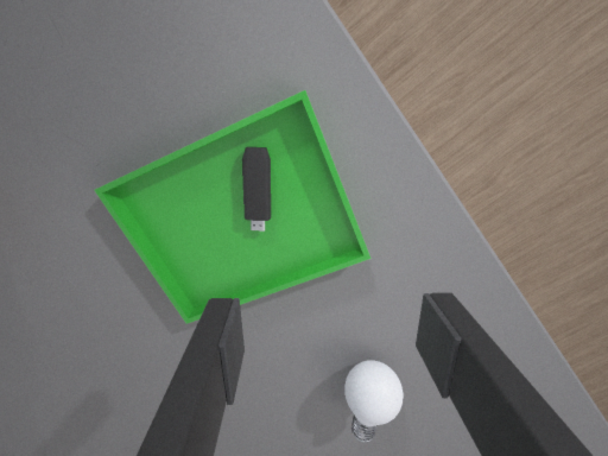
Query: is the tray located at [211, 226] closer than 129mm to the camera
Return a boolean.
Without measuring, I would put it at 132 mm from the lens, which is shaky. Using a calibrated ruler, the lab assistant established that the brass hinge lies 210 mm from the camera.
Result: False.
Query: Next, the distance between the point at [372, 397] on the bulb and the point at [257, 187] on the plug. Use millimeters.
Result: 141mm.
